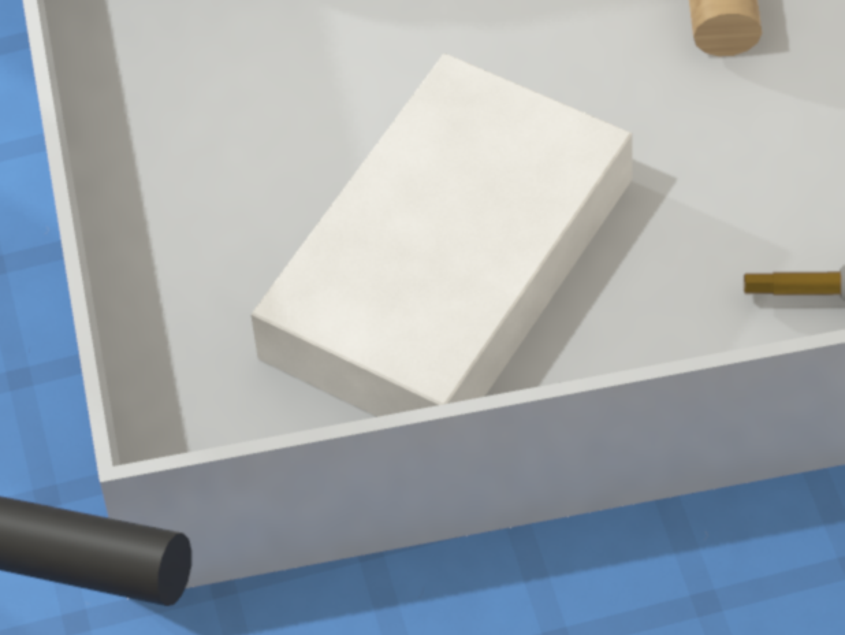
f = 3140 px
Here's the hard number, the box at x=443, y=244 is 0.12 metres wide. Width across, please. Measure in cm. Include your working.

Actual span = 12.0 cm (your figure)
So the width is 12.0 cm.
